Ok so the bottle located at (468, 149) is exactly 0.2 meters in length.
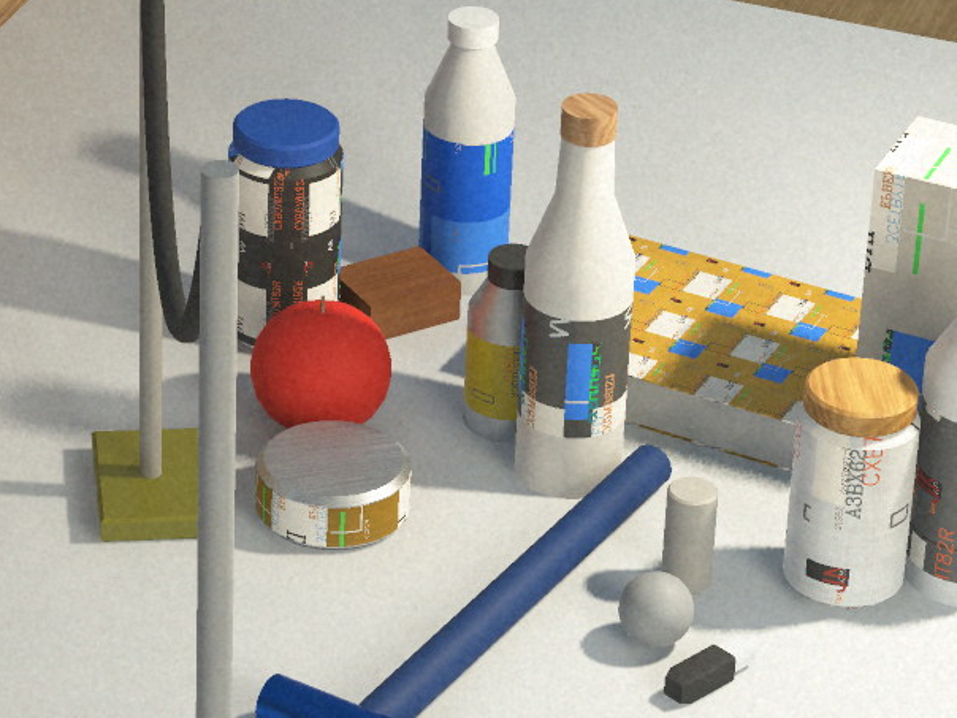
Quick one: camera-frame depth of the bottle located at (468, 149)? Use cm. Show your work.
Actual span ≈ 20.0 cm, as given
Edges: (461, 294), (473, 7)
Span in the image = √((473 - 461)² + (294 - 7)²) = 287 px
Focal length ≈ 4150 px
Distance = focal length × actual span / span in the image = 4150 × 20.0 / 287 = 289.2 cm
